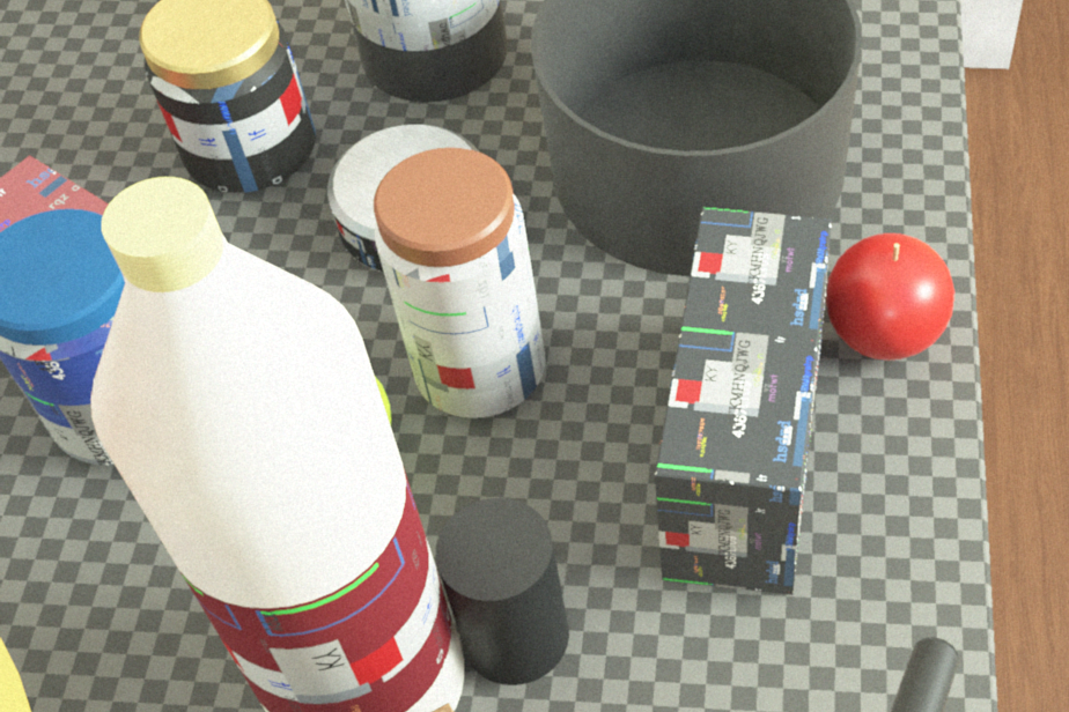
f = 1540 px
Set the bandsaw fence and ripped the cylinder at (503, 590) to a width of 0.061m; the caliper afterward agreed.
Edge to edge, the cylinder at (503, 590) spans 0.061m.
